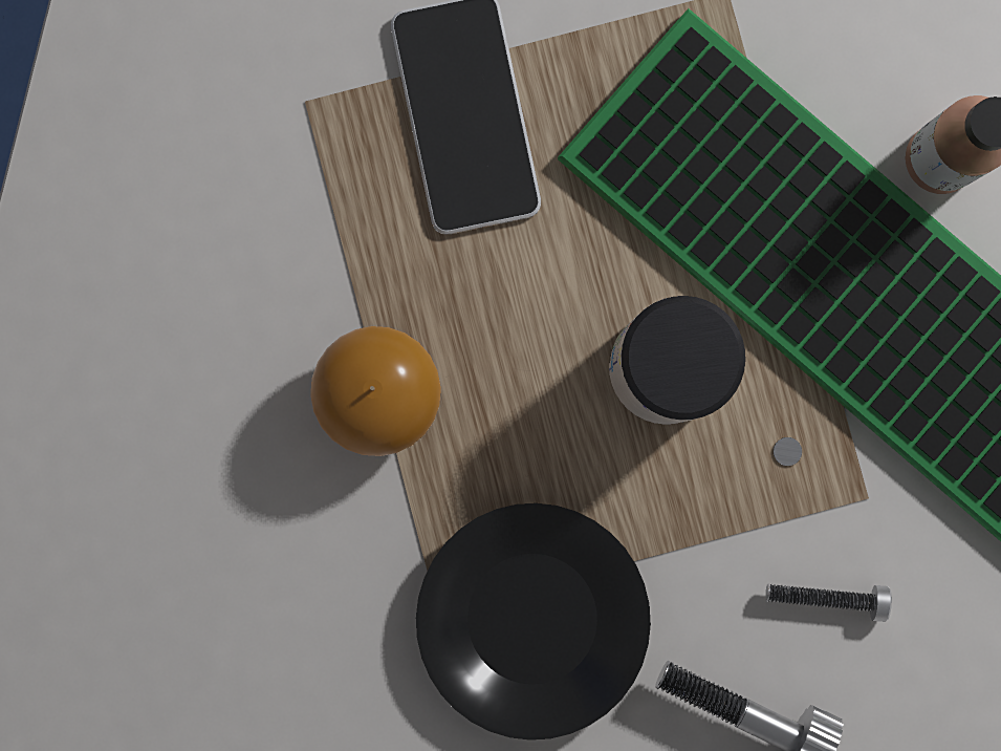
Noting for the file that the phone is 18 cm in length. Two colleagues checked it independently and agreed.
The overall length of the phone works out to 18 cm.
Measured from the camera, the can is 134.6 cm away.
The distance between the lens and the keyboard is 146.5 cm.
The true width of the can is 10 cm.
